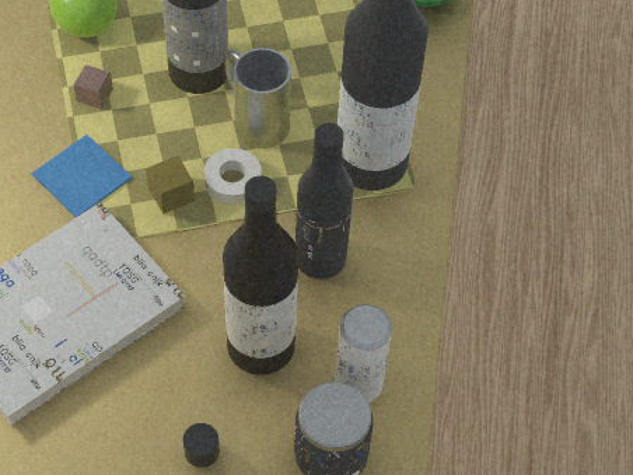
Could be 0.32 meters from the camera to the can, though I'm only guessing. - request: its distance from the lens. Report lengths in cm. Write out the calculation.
Physical size ≈ 5.2 cm
Edges: (337, 348), (387, 356)
Size in the image = sqrt((387 - 337)^2 + (356 - 348)^2) = 51 px
Focal length ≈ 1380 px
Distance = focal length * physical size / size in the image = 1380 * 5.2 / 51 = 140.7 cm
